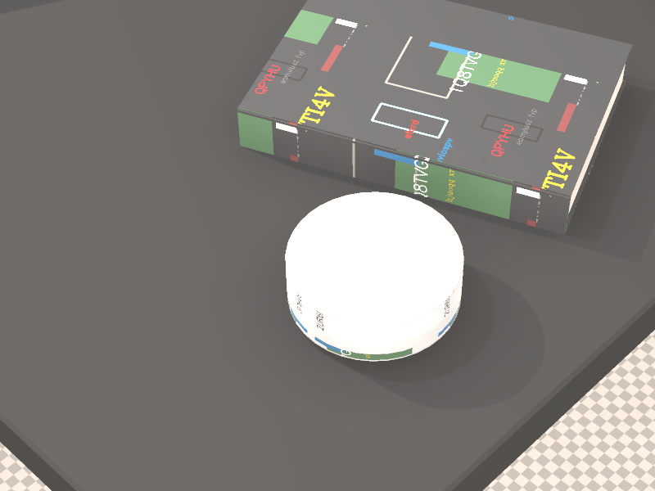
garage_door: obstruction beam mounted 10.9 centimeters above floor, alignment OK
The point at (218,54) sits 86.3 centimeters from the camera.
